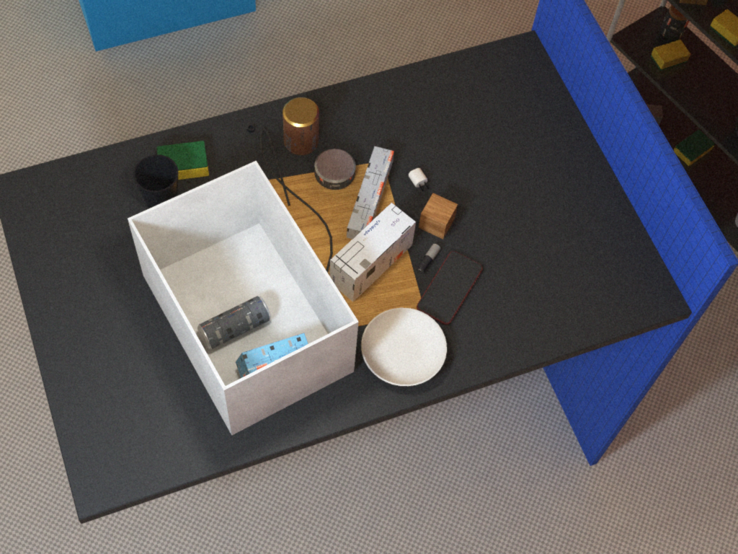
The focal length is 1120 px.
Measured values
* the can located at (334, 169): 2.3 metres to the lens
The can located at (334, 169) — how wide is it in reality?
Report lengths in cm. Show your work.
Depth: about 230.0 cm (given)
Edge pixels: (314, 169), (354, 169)
Apparent size = 354 - 314 = 40 px
Physical size = depth * apparent size / focal length = 230.0 * 40 / 1120 = 8.2 cm
